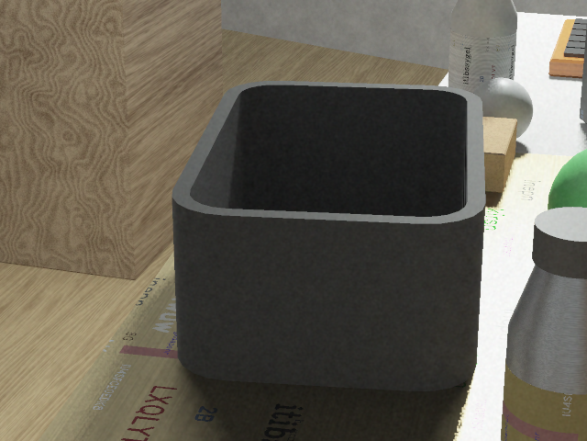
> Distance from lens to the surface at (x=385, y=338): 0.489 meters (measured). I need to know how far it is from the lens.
0.489 meters.
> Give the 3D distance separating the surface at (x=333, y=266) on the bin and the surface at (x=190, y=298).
0.054 meters.
